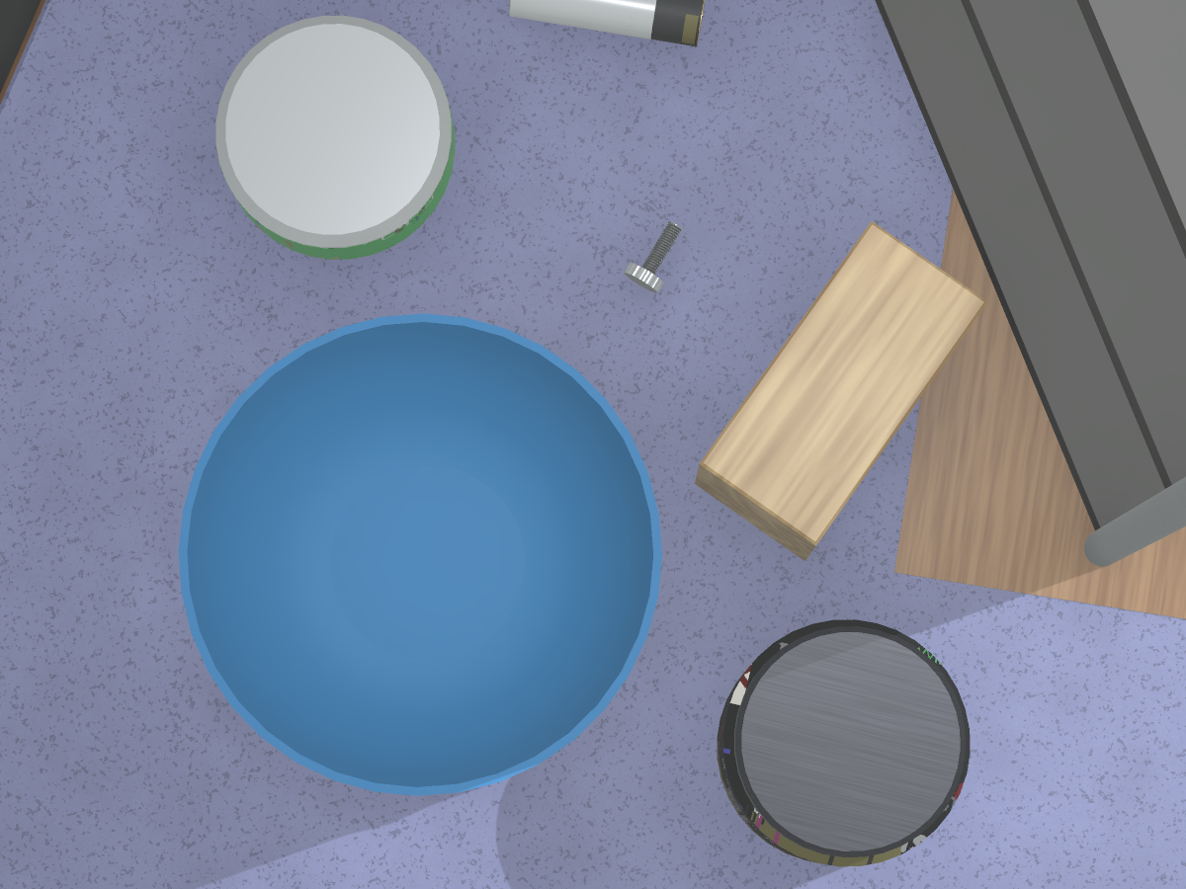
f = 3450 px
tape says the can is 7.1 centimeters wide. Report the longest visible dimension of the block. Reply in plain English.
9.6 centimeters end to end.
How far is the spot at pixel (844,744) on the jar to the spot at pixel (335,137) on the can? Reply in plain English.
I get 24.3 centimeters.
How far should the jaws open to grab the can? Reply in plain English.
7.1 centimeters wide.
